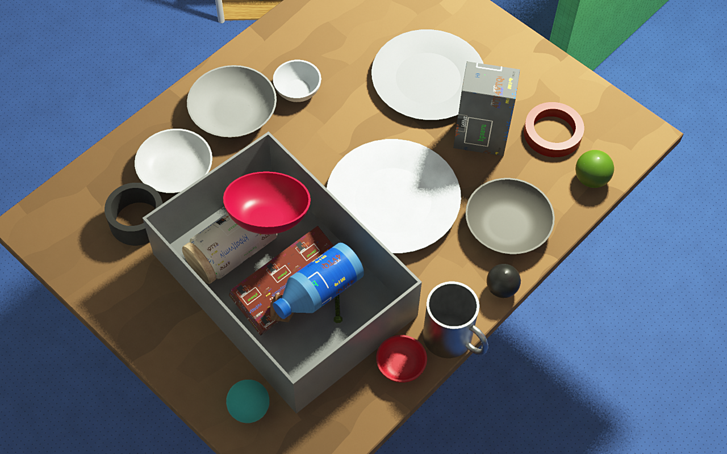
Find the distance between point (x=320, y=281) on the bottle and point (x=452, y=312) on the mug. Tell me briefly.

Just about 0.8 ft.

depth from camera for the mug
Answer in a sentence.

It's 6.1 ft away.

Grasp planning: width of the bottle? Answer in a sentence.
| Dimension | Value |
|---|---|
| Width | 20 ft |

About 0.2 ft, going by the photo. Is 20 ft a typo?

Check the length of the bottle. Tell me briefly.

Maybe 0.5 ft.

